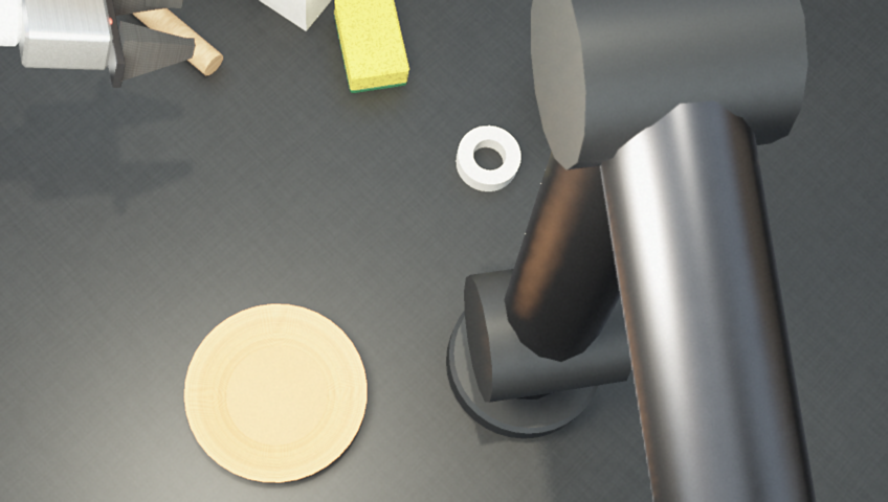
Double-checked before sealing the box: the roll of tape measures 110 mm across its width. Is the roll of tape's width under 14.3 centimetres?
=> yes
